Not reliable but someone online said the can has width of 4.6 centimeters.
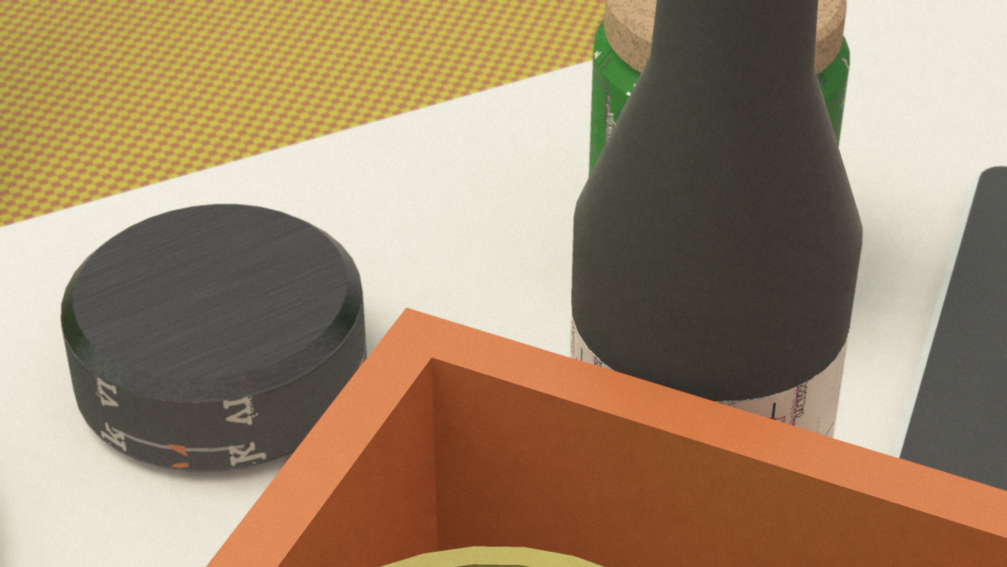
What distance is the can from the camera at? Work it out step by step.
Physical size ≈ 8.2 cm
Opposite edges: (66, 354), (364, 320)
Apparent size = √((364 − 66)² + (354 − 320)²) = 300 px
Focal length ≈ 1960 px
Depth = focal length × physical size / apparent size = 1960 × 8.2 / 300 = 53.6 cm
